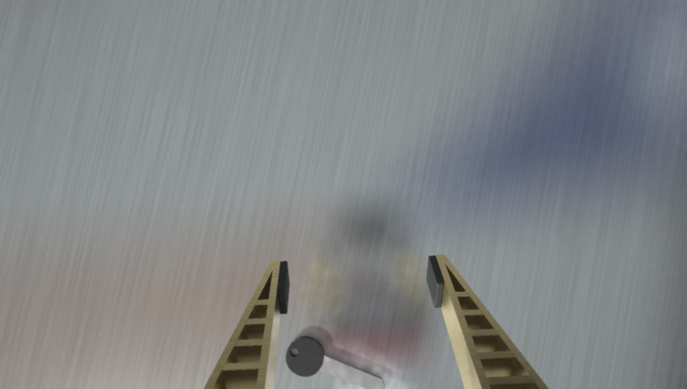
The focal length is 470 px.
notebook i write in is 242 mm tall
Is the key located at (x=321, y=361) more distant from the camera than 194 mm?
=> Yes
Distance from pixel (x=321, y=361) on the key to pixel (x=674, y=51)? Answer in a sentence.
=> Taking depth into account, pixel (x=321, y=361) on the key and pixel (x=674, y=51) are 234 mm apart.
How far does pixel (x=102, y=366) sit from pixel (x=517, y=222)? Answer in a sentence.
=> Measured point to point, pixel (x=517, y=222) and pixel (x=102, y=366) are 222 mm apart.
